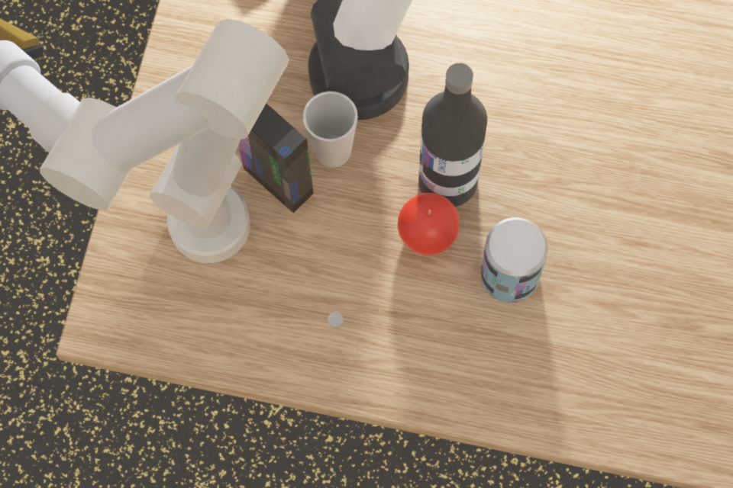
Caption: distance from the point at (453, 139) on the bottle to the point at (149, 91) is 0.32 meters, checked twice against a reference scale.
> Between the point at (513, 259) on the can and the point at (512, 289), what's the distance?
~0.04 meters.
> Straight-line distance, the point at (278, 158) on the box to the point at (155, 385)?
~0.79 meters.
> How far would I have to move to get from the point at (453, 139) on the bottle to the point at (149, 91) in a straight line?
0.32 meters.
